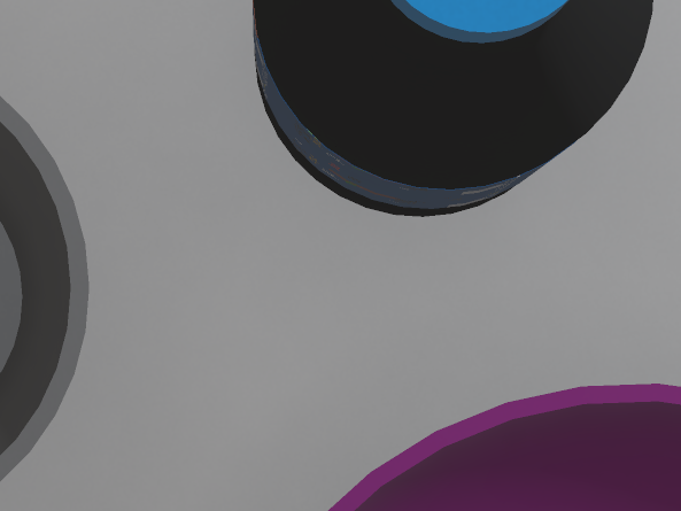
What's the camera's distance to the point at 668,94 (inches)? 30.5 inches
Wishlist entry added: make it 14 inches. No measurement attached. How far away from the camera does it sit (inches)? 30.5 inches
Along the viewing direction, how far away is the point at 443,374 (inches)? 30.4 inches
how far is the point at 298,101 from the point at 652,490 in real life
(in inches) 5.9 inches
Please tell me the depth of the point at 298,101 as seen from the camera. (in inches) 25 inches
